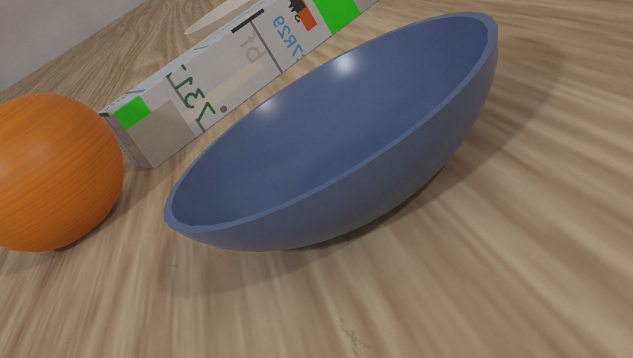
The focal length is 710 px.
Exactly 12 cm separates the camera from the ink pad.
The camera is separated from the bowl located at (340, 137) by 26.8 cm.
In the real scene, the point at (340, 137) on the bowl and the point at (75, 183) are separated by 14.2 cm, point to point.
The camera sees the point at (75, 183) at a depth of 33.7 cm.
